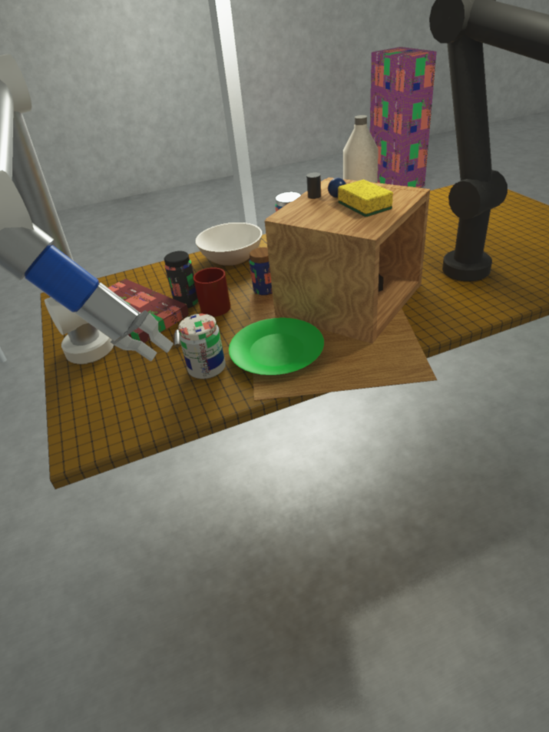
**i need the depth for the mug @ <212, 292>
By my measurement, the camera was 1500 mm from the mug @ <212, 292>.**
1500 mm.

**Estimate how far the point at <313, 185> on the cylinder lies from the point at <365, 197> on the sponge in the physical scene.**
Approx. 194 mm.

